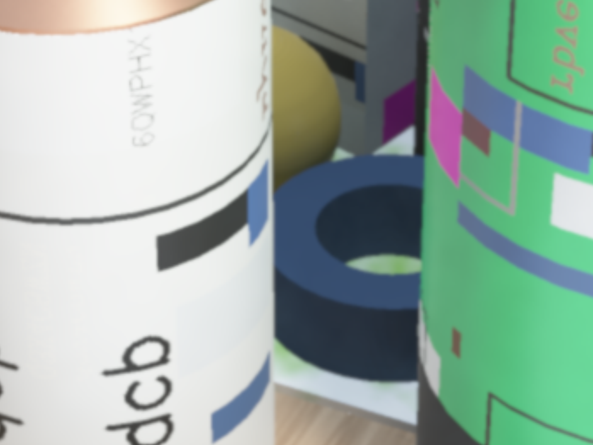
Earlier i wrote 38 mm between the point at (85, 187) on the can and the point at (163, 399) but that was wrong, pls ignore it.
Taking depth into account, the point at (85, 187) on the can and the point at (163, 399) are 49 mm apart.
